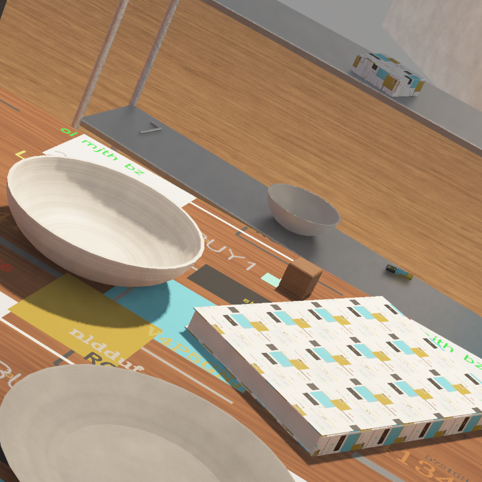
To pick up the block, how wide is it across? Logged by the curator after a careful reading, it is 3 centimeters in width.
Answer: 3 centimeters
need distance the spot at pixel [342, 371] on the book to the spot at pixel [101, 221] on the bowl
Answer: 25.8 centimeters
